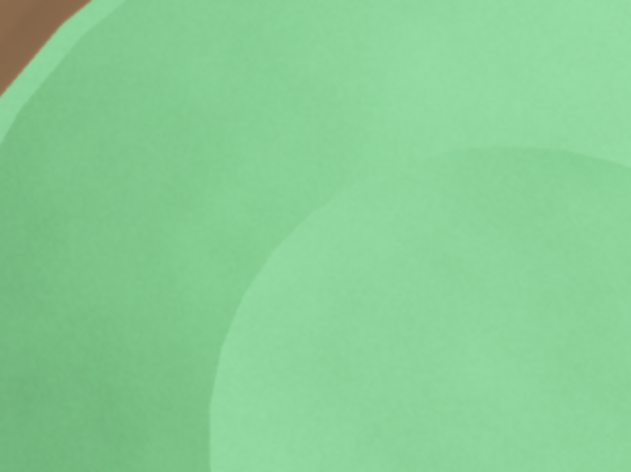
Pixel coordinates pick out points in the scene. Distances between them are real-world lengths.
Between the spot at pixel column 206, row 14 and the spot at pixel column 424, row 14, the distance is 3.3 centimeters.
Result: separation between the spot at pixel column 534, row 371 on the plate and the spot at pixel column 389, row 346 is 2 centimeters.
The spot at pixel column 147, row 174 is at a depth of 21.4 centimeters.
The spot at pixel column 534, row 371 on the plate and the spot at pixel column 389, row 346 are 2 centimeters apart.
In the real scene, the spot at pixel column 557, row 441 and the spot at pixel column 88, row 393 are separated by 6.2 centimeters, point to point.
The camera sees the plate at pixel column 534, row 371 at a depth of 21.9 centimeters.
